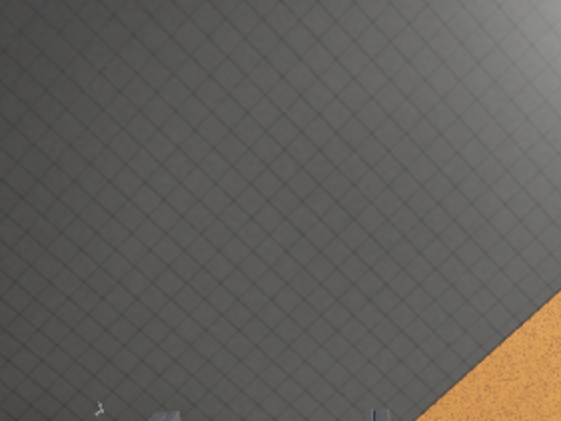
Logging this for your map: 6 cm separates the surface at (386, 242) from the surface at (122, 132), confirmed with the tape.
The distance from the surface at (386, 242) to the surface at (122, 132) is 6 cm.
